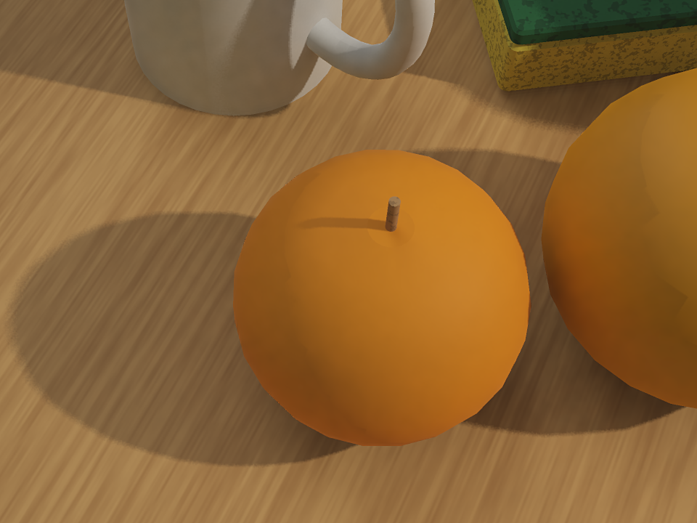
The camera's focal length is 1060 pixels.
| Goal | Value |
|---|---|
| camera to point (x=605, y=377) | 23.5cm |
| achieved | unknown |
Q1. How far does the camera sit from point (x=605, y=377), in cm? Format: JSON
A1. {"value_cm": 28.7}

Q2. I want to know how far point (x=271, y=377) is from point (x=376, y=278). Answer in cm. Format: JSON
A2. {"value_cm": 3.6}

